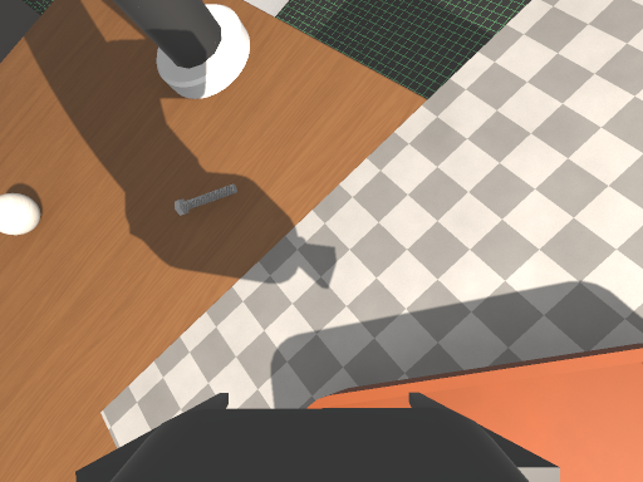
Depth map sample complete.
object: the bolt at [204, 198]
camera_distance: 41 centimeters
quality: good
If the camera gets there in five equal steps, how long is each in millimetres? 82 mm
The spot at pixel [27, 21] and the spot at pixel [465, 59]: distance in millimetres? around 1701 mm
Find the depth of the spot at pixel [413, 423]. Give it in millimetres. around 118 mm
